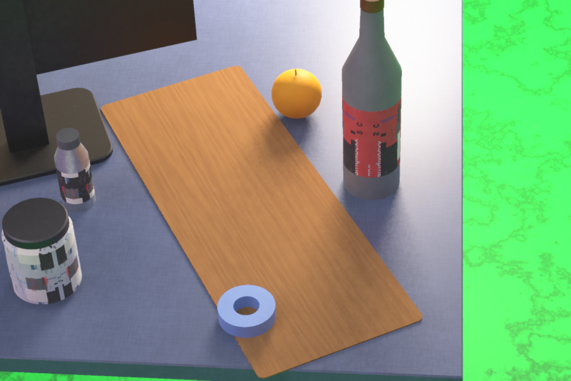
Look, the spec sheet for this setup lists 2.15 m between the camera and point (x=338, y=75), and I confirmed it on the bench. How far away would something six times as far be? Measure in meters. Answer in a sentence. That comes to 12.9 m.
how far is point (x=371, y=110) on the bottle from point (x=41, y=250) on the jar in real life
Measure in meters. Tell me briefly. 0.44 m
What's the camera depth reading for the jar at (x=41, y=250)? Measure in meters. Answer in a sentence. It's 1.76 m away.
